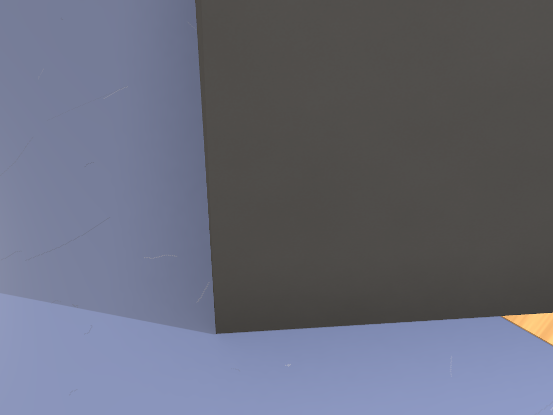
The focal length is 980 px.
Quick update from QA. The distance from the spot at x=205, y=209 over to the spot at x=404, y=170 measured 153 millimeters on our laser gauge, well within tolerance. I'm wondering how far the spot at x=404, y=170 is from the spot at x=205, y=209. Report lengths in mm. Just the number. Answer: 153
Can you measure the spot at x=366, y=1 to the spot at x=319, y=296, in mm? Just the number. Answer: 158
